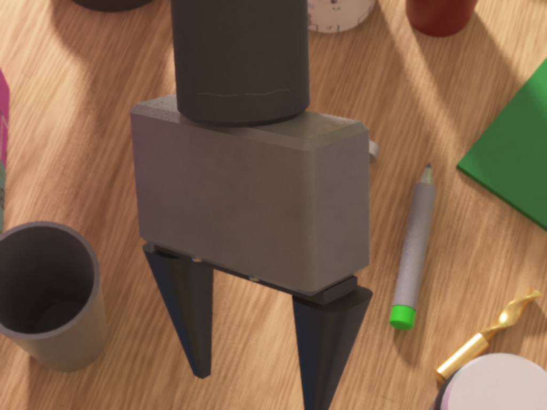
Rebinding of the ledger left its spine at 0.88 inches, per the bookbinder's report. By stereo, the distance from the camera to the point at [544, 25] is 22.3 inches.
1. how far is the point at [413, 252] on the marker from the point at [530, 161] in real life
3 inches
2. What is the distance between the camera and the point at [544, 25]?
You said it's 22.3 inches.
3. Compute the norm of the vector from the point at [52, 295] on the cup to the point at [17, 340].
I get 2.6 inches.
